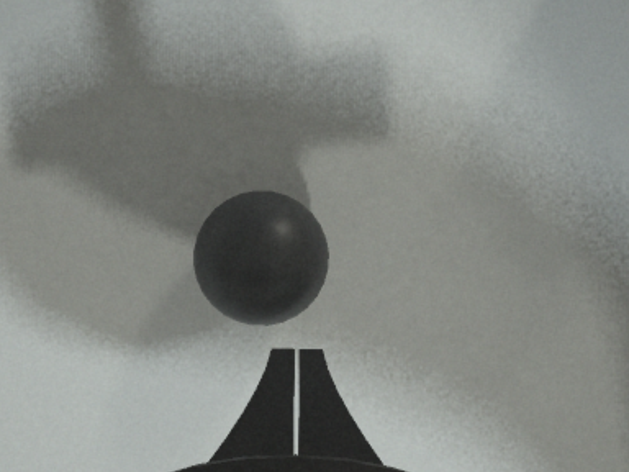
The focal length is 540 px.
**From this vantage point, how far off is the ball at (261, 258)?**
143 mm

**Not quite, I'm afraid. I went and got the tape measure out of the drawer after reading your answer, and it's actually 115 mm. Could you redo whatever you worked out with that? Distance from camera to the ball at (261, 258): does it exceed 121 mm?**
no

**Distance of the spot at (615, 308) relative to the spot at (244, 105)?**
125 mm

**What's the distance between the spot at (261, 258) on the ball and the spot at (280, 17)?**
68 mm

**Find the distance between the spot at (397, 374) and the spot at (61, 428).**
95 mm

